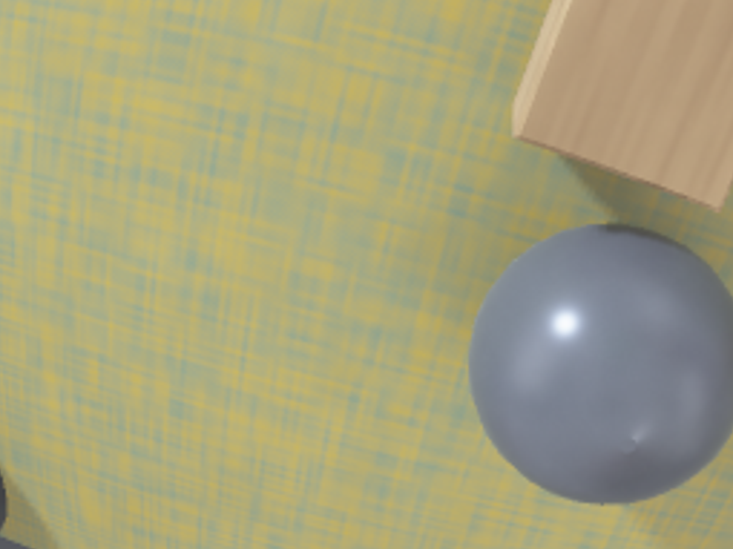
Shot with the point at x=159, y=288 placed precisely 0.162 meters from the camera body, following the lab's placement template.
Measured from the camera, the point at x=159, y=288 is 0.162 meters away.
